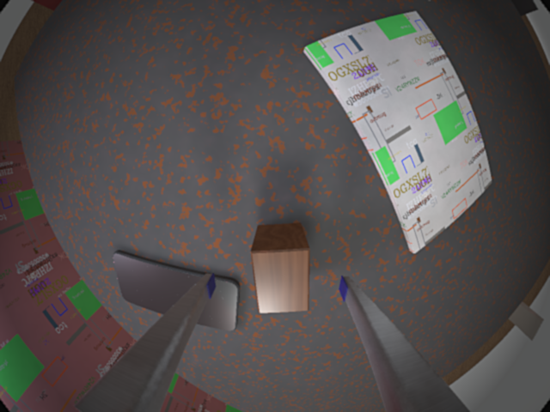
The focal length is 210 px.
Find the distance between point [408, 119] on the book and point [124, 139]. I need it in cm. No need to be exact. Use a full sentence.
The 3D distance between point [408, 119] on the book and point [124, 139] comes to 27 cm.
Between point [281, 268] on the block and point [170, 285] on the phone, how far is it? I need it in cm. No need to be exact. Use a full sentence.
The straight-line distance between point [170, 285] on the phone and point [281, 268] on the block is 14 cm.
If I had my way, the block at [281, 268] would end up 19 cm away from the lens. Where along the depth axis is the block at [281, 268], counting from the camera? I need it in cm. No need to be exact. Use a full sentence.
Relative to the camera, the block at [281, 268] sits at a depth of 13 cm.
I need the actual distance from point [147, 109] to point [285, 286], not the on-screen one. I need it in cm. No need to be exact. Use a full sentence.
The segment joining point [147, 109] and point [285, 286] has a length of 20 cm.
